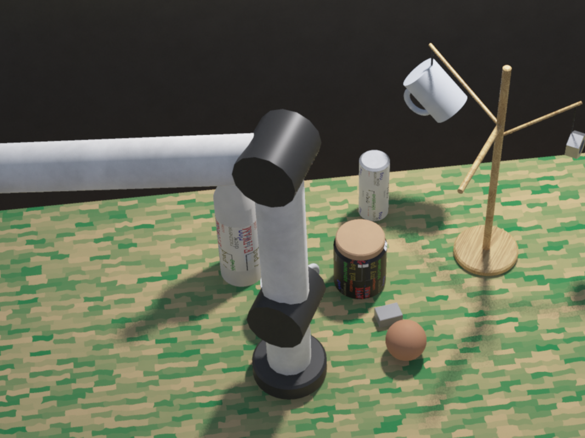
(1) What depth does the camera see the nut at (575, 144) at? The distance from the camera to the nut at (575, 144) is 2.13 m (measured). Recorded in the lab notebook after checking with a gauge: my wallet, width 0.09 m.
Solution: 2.13 m
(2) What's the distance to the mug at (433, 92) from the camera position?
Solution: 2.22 m
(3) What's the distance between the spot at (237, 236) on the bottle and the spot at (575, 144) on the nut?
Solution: 0.56 m
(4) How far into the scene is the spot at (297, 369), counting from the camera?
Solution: 2.12 m
